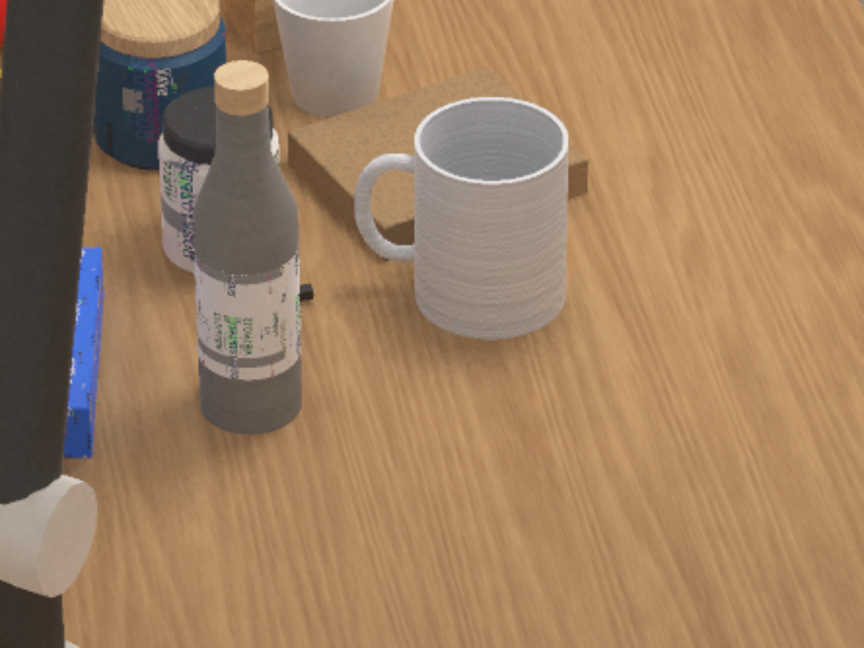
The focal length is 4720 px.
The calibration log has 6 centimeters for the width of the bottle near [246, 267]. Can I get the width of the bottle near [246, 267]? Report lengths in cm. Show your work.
Real size ≈ 6.0 cm, as given
There's nothing to calculate: the width is 6.0 cm.
